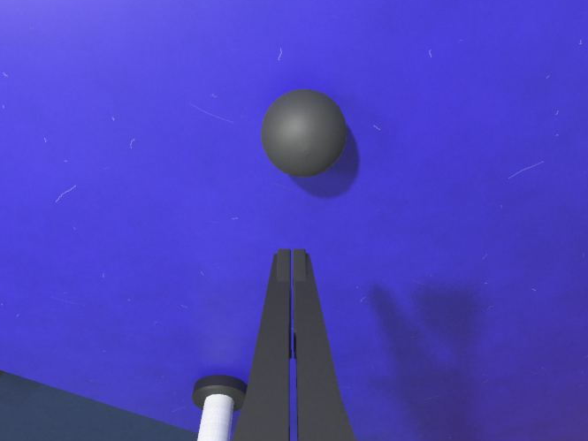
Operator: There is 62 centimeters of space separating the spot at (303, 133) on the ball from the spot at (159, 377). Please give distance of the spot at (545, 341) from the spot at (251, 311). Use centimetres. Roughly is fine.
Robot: 56
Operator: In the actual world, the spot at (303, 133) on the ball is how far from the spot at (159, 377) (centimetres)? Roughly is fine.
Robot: 62
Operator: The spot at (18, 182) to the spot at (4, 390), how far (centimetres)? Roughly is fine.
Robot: 267
